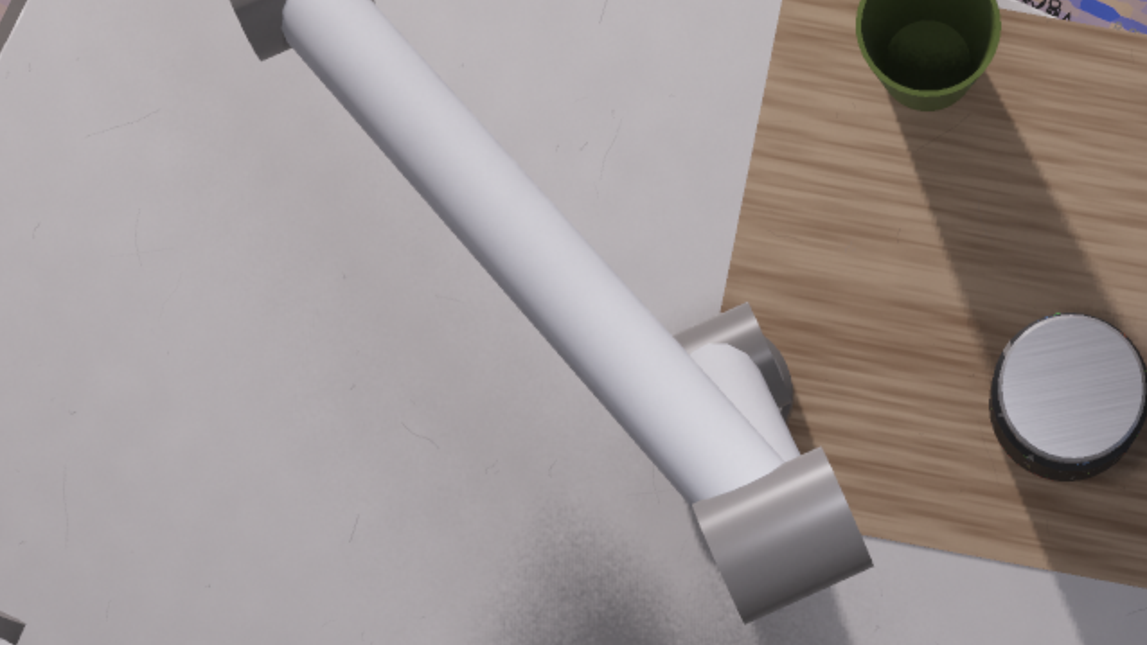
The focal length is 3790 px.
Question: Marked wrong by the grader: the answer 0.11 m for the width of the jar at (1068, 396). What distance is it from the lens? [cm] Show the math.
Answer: Real size ≈ 8.9 cm
Endpoints: (1009, 455), (1126, 338)
Size in pixels = √((1126 - 1009)² + (455 - 338)²) = 165 px
Distance from the camera = focal length × real size / size in pixels = 3790 × 8.9 / 165 = 204.4 cm
